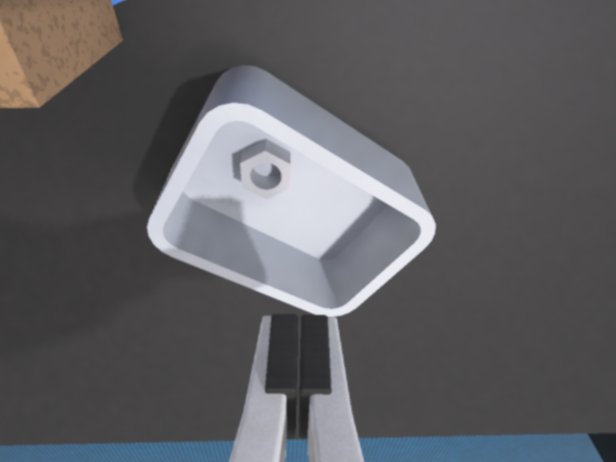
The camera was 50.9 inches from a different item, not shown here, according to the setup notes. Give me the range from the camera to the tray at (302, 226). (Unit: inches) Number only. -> 7.1
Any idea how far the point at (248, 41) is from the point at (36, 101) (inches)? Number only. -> 2.8
